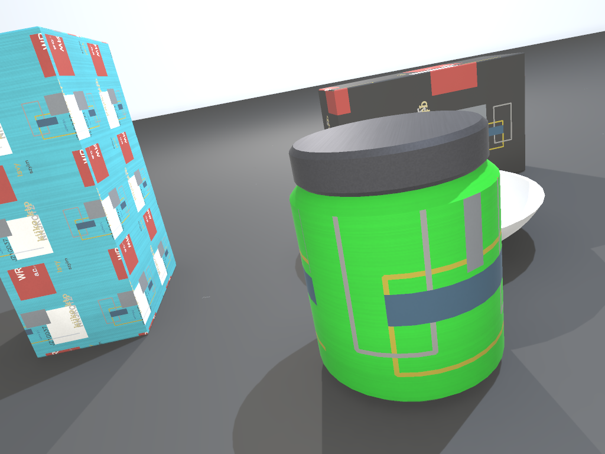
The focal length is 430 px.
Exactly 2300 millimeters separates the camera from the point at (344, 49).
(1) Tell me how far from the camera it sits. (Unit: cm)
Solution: 230cm
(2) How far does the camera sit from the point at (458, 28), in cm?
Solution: Approx. 226cm
